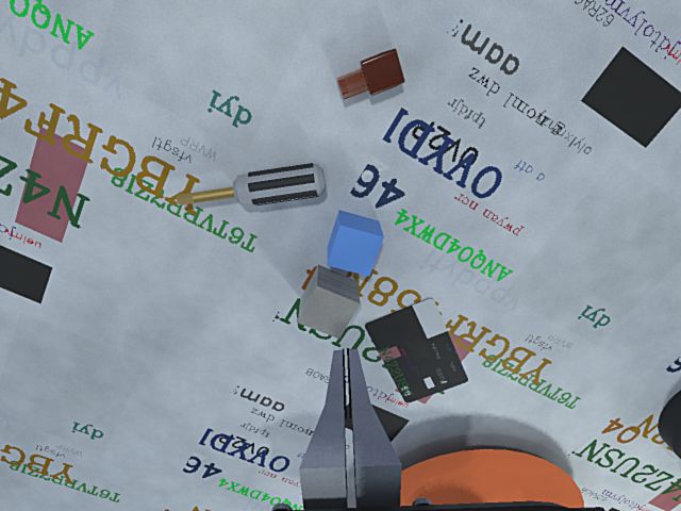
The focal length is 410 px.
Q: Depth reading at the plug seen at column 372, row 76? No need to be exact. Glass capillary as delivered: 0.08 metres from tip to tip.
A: ~0.22 metres.
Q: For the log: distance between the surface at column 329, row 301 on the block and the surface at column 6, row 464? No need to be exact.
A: ~0.33 metres.
